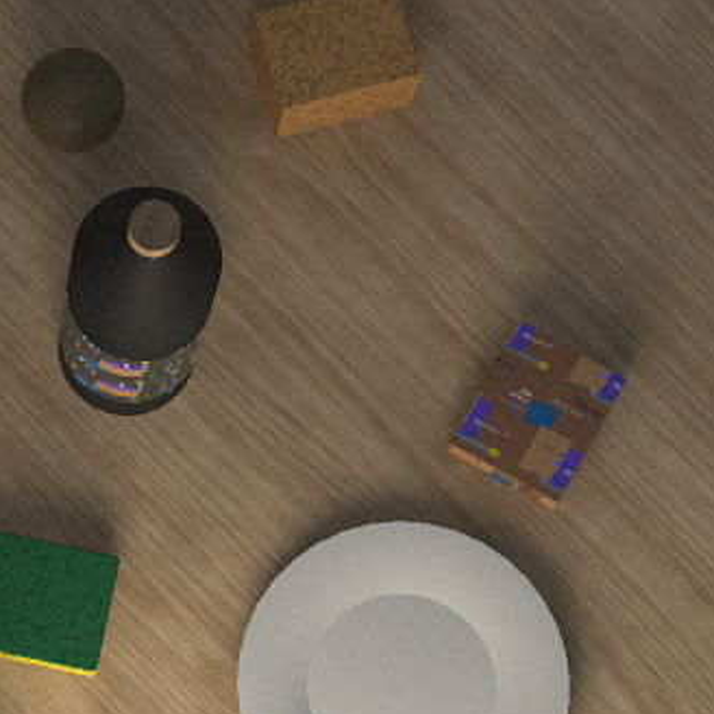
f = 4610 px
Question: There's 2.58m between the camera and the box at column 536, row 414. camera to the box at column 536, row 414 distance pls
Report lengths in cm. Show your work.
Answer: Depth = 258.0 cm (from the question)
Answer: 258.0 cm
